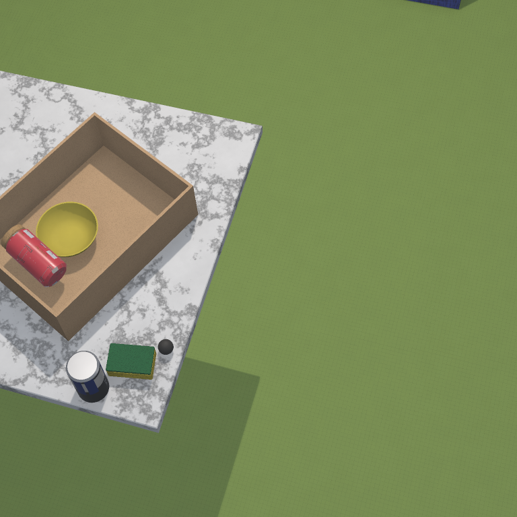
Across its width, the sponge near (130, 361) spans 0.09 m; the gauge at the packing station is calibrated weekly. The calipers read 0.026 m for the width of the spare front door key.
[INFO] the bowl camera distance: 3 m
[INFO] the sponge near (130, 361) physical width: 0.09 m
